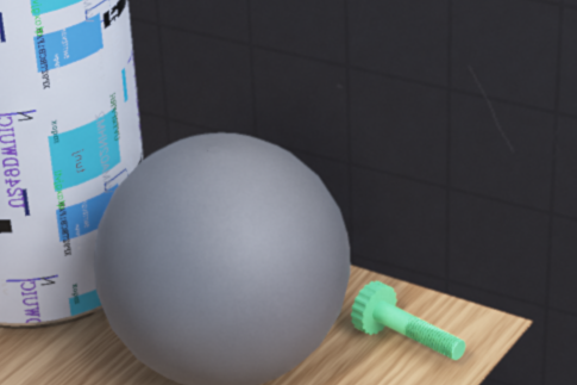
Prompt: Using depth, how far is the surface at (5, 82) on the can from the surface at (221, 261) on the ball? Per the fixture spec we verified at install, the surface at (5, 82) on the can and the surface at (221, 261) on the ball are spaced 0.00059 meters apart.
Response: 0.00059 meters can't be right. It looks like about 0.075 meters.

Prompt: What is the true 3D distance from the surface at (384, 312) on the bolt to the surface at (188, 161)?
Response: 0.076 meters

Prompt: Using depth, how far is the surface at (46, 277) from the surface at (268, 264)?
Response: 0.081 meters

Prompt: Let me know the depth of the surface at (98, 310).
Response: 0.502 meters

